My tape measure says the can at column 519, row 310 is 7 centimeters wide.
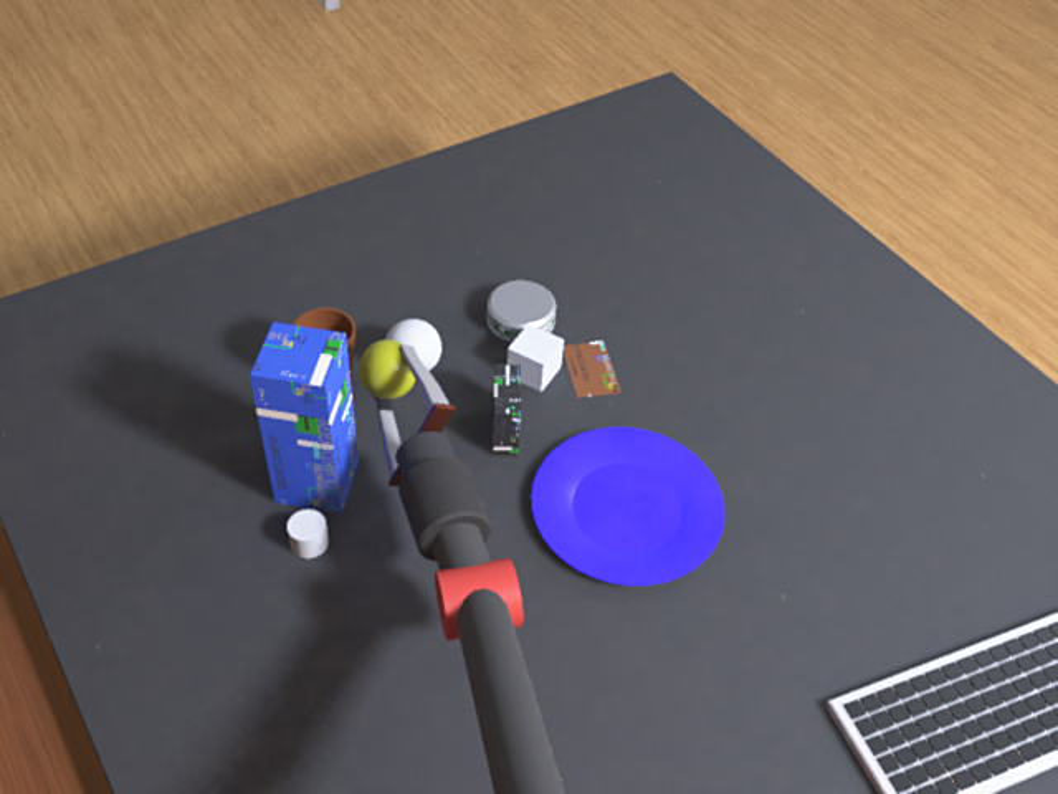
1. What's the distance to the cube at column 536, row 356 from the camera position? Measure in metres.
1.12 m
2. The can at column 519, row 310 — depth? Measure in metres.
1.17 m
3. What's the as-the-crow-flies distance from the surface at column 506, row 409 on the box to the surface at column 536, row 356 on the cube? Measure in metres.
0.1 m
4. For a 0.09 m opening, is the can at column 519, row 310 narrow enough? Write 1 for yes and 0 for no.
1
